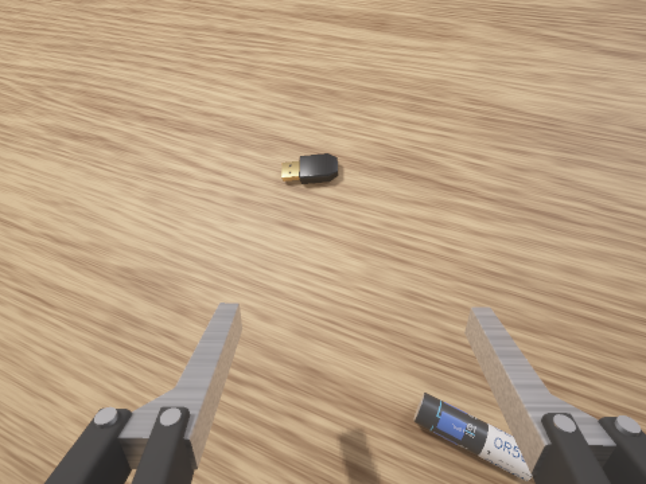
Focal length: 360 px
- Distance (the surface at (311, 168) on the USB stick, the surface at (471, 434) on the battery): 167 mm
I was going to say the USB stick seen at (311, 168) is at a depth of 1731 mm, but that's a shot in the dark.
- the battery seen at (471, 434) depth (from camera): 154 mm
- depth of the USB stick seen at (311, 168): 230 mm
